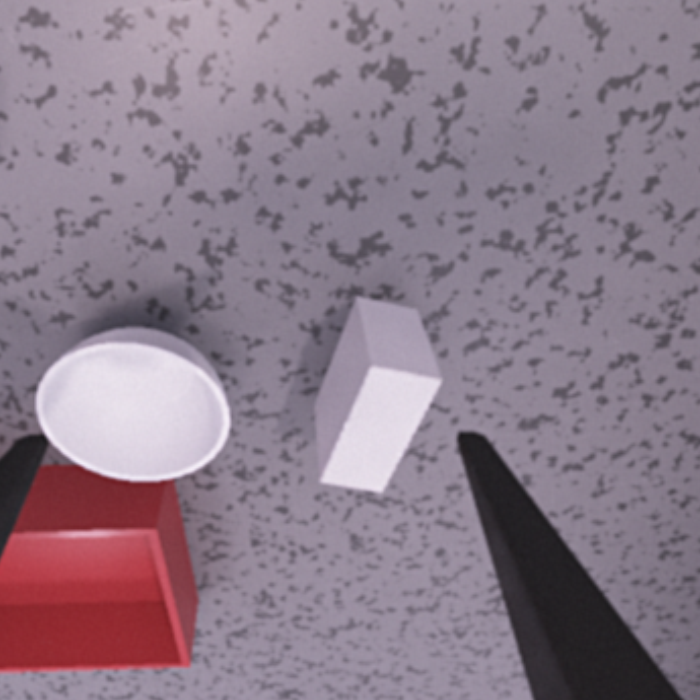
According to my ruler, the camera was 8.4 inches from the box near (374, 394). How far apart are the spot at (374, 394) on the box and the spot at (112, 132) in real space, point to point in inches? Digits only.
5.4
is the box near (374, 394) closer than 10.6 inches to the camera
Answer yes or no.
yes
